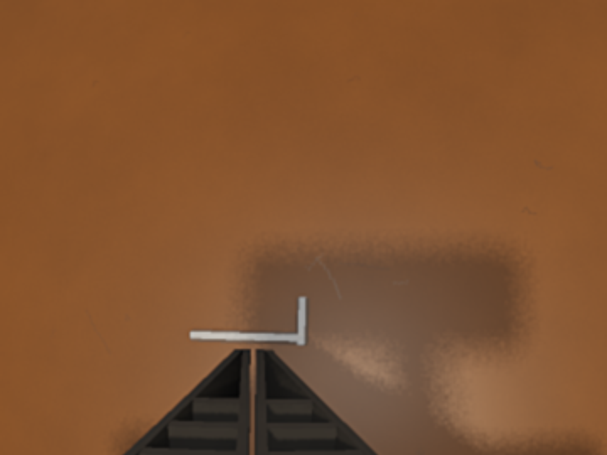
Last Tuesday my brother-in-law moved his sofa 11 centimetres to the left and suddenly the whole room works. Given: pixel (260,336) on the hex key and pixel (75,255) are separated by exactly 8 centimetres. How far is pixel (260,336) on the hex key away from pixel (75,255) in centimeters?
8 centimetres
